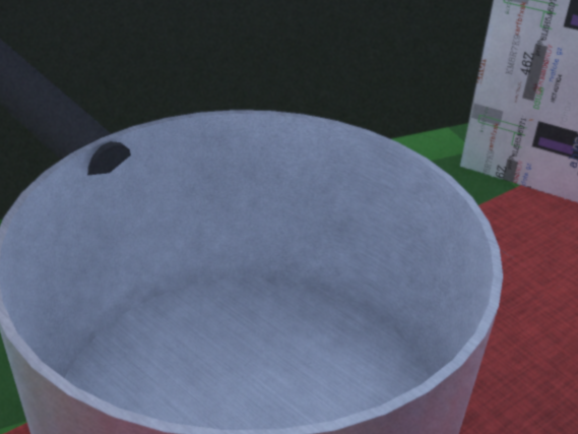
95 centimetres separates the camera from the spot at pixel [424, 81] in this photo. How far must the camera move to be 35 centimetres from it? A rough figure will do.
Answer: 60 centimetres
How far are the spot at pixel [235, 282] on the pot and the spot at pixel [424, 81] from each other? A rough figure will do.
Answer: 62 centimetres
